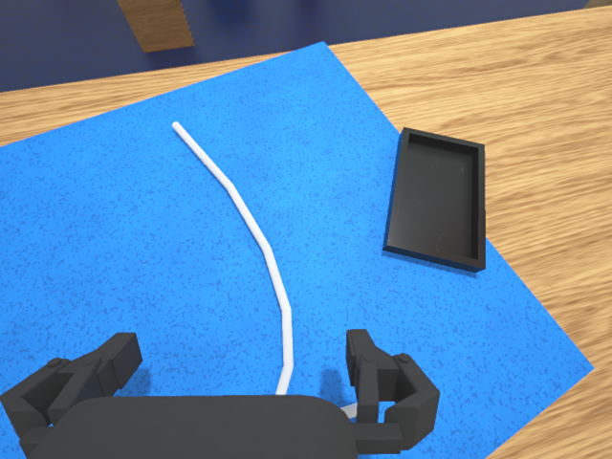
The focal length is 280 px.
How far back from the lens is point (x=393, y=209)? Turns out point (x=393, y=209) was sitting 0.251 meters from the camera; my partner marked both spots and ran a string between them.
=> 0.251 meters
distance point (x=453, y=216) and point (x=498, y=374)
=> 0.135 meters
